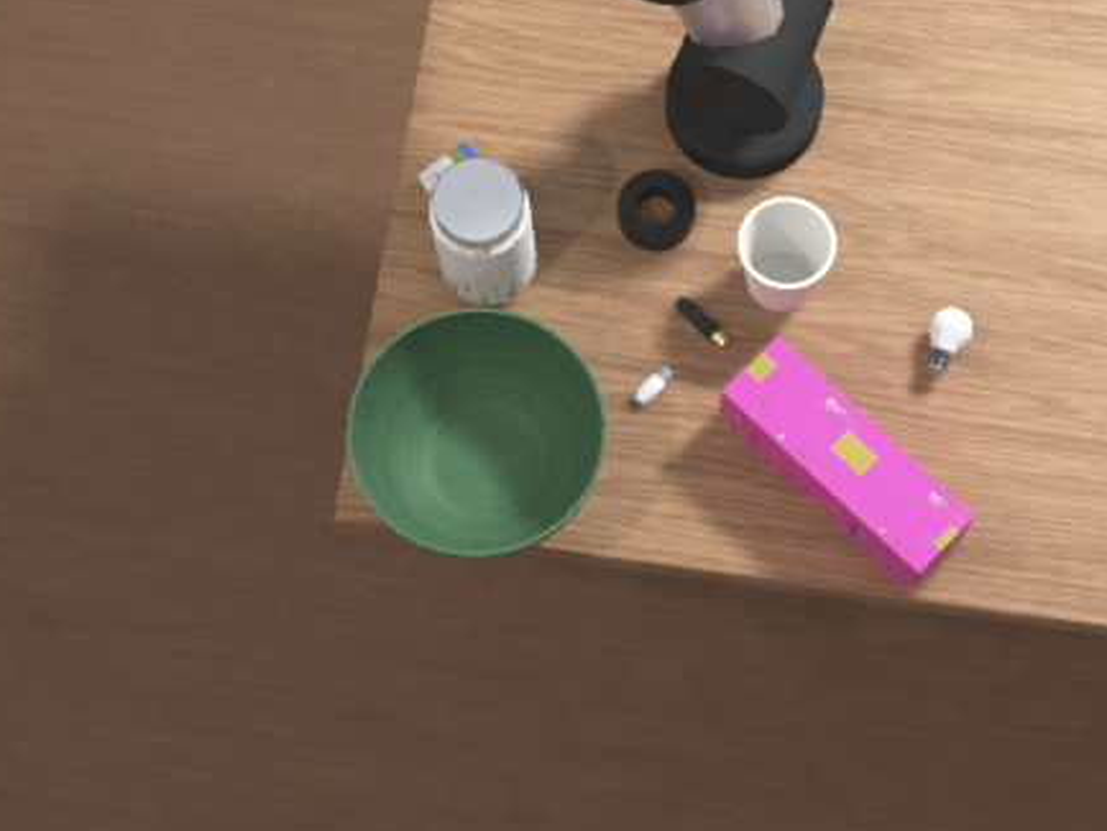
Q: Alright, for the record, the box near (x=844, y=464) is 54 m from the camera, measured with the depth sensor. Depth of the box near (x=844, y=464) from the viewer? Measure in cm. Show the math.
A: 54 m can't be right, so I'll go by the picture.
True size ≈ 7.6 cm
Endpoints: (808, 500), (876, 427)
Size in the image = √((876 − 808)² + (500 − 427)²) = 100 px
Focal length ≈ 2060 px
Distance from the camera = focal length × true size / size in the image = 2060 × 7.6 / 100 = 156.6 cm
